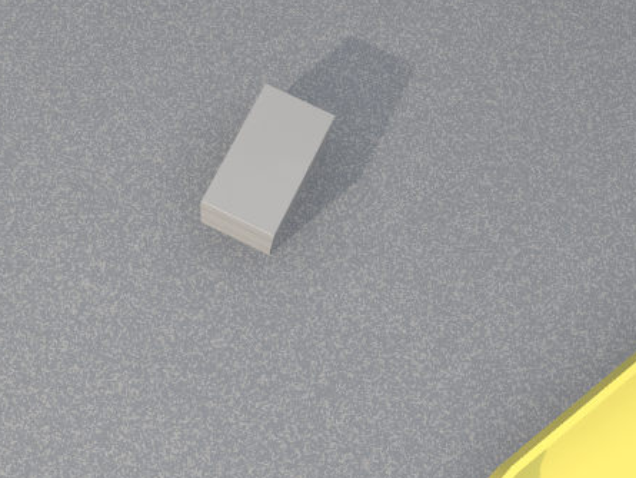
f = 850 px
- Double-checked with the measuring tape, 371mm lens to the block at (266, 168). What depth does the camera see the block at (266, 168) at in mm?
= 371
